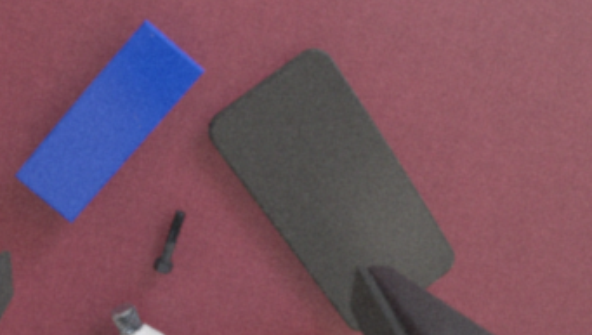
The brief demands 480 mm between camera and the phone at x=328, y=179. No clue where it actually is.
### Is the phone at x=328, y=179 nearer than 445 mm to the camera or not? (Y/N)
Y

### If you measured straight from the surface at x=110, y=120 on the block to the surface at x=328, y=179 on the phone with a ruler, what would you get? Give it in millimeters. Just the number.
117

